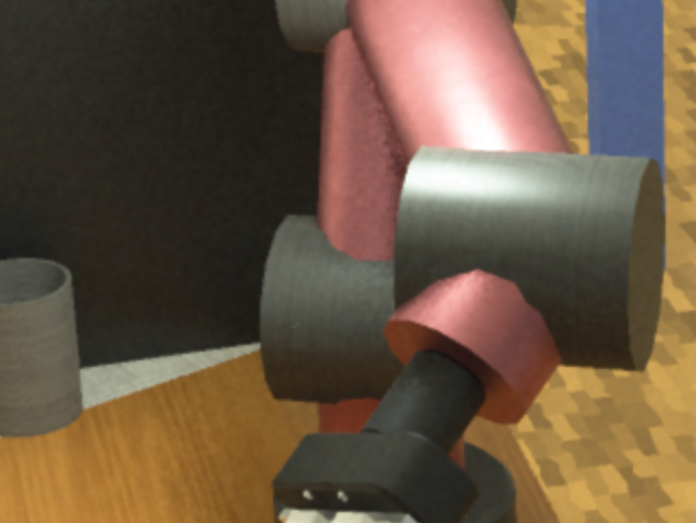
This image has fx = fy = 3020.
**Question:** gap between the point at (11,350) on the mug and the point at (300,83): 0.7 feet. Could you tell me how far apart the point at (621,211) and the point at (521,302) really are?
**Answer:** 0.2 feet.

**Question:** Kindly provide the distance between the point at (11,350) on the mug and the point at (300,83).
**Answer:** 0.7 feet.

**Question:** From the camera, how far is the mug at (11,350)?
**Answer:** 5.1 feet.

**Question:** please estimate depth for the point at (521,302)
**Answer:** 4 feet.

